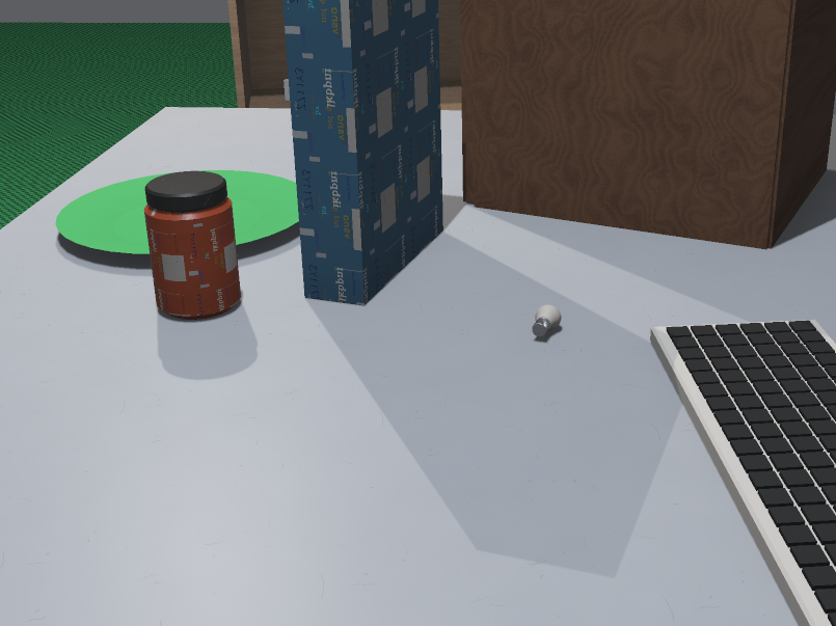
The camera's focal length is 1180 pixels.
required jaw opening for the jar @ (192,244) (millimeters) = 68
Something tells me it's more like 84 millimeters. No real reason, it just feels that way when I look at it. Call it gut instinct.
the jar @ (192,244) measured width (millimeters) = 68
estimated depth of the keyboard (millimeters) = 678
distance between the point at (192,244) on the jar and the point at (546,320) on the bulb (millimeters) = 288
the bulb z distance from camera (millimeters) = 925
